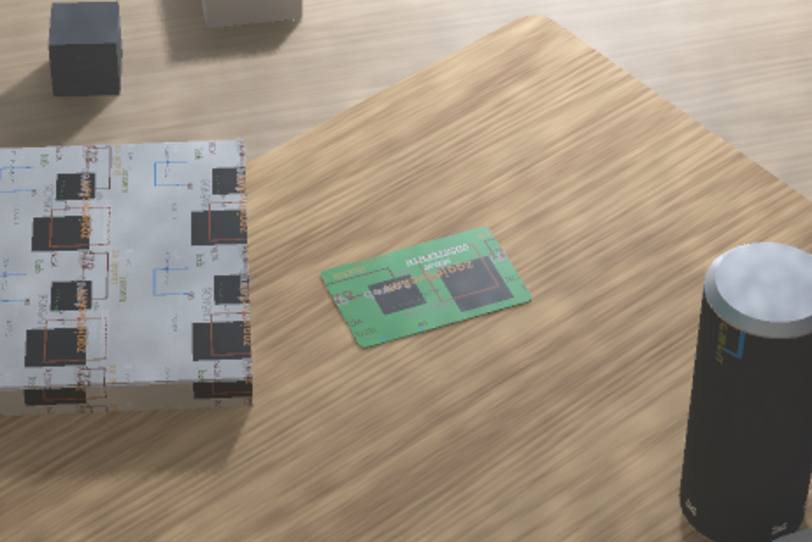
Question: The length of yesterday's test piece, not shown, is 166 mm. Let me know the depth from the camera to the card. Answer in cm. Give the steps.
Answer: Actual size ≈ 8.4 cm
Opposite edges: (341, 310), (508, 263)
Apparent size = √((508 − 341)² + (310 − 263)²) = 173 px
Focal length ≈ 2610 px
Distance from the camera = focal length × actual size ÷ apparent size = 2610 × 8.4 ÷ 173 = 126.7 cm
